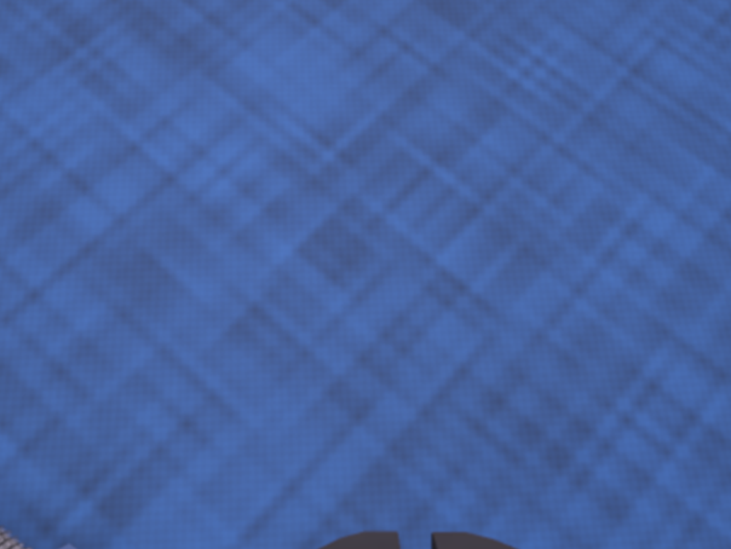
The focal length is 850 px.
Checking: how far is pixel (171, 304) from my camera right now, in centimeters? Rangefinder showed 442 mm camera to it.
44.2 cm

